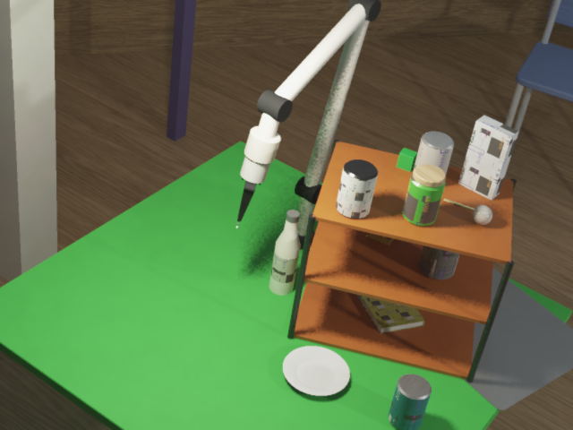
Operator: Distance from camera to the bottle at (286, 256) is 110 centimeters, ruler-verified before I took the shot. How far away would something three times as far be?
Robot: 330 centimeters.
